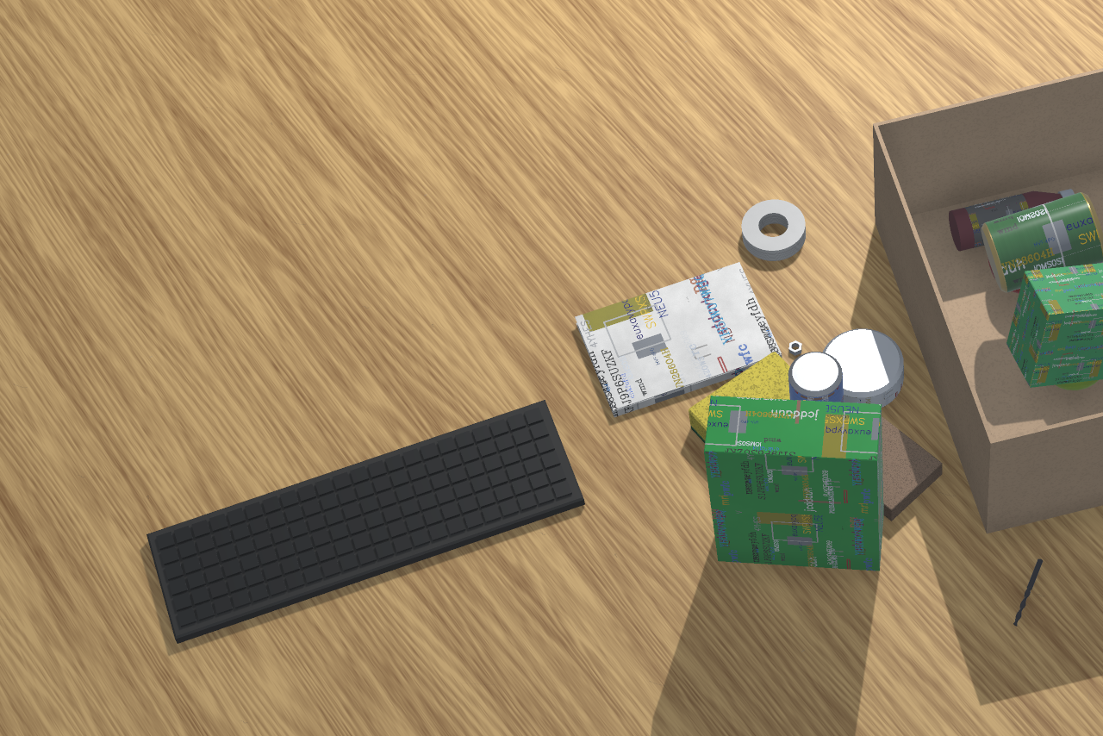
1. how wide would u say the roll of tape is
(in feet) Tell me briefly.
Width-wise, the roll of tape comes in at 0.2 feet.
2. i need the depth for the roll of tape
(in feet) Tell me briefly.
Relative to the camera, the roll of tape sits at a depth of 9.1 feet.
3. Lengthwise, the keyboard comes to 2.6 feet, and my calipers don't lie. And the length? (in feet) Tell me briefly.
The longest visible dimension of the keyboard is 2.6 feet.
